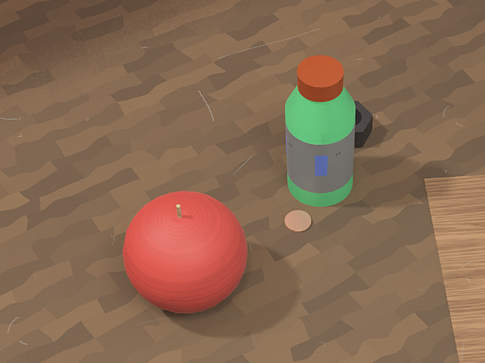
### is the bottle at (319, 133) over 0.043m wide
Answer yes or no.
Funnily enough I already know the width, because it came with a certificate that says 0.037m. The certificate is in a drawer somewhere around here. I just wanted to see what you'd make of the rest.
No.

